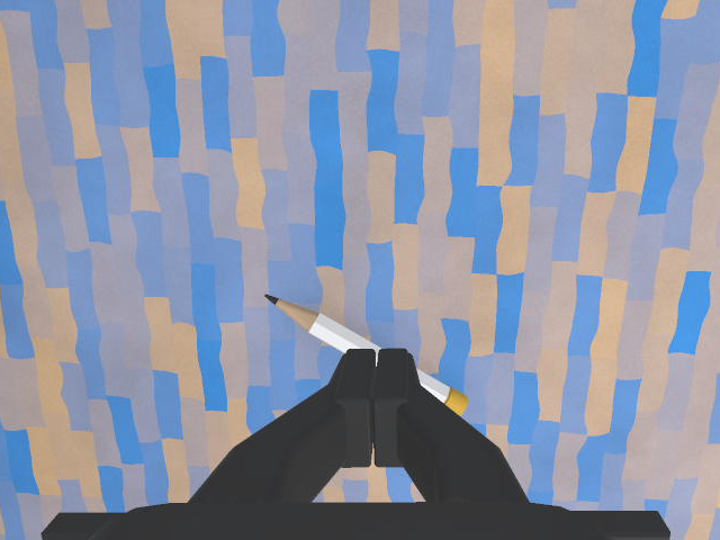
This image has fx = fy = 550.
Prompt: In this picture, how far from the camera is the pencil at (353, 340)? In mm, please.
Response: approximately 217 millimeters

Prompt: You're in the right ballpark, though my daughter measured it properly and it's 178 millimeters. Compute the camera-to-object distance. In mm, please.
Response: 178 millimeters

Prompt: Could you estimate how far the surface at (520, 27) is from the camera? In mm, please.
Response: approximately 152 millimeters

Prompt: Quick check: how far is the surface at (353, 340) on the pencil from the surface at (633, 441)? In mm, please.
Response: approximately 104 millimeters

